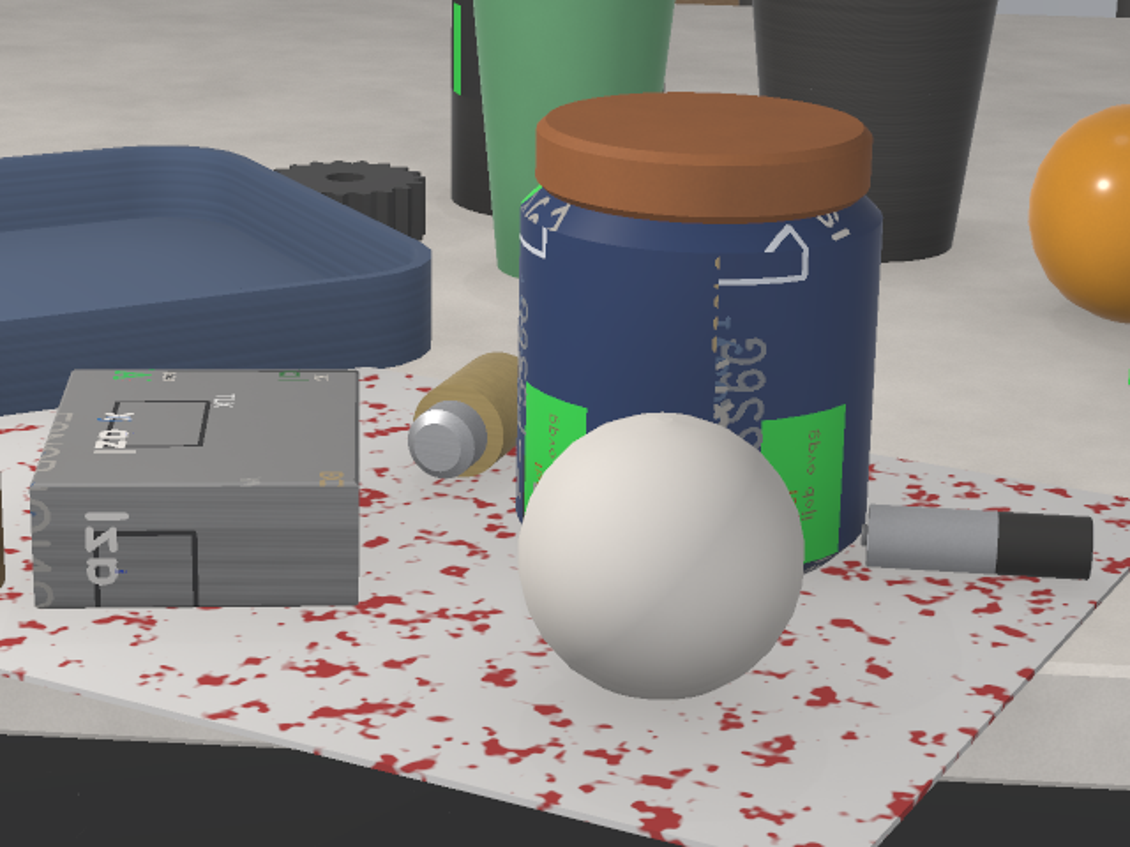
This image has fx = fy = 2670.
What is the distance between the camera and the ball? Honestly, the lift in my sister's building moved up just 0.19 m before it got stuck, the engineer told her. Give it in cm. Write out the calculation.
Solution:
True size ~ 5.6 cm
Edge pixels: (561, 657), (763, 455)
Size in pixels = sqrt((763 - 561)**2 + (657 - 455)**2) = 286 px
Depth = focal length * true size / size in pixels = 2670 * 5.6 / 286 = 52.3 cm
